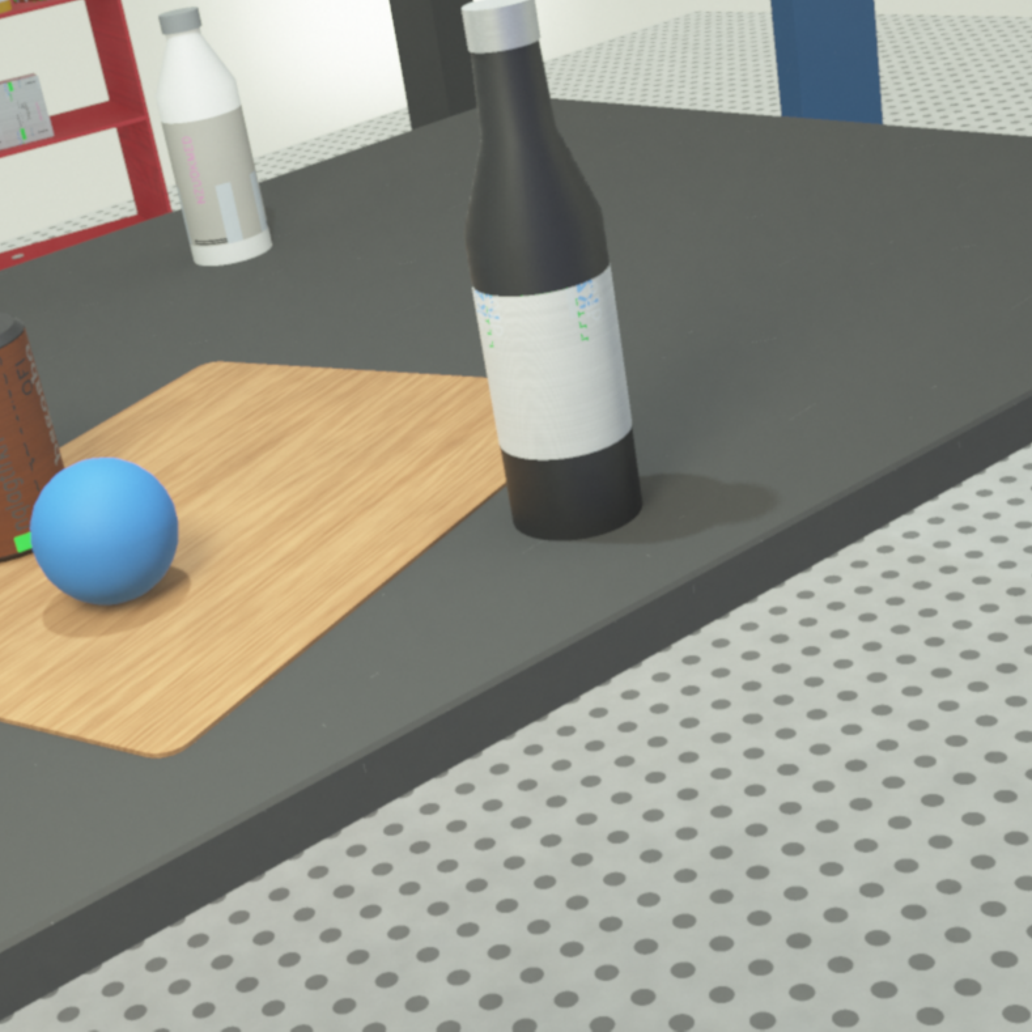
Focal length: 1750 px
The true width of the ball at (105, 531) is 6.5 cm.
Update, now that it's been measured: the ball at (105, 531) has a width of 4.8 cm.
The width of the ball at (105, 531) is 4.8 cm.
